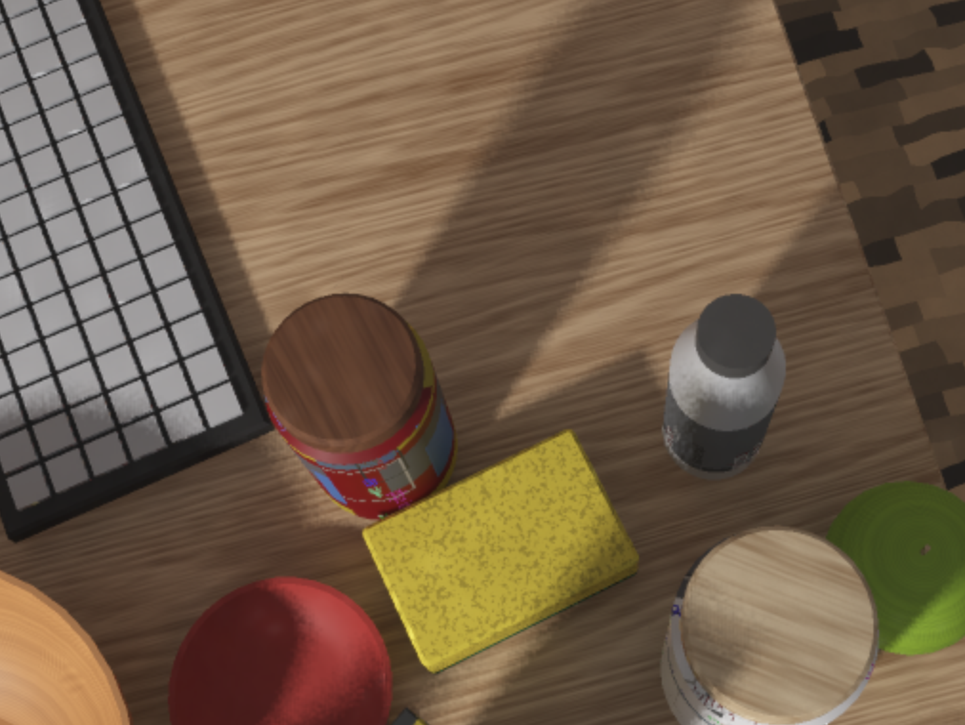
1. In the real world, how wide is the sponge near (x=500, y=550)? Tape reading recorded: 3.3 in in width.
3.3 in
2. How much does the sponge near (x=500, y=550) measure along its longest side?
~4.9 in
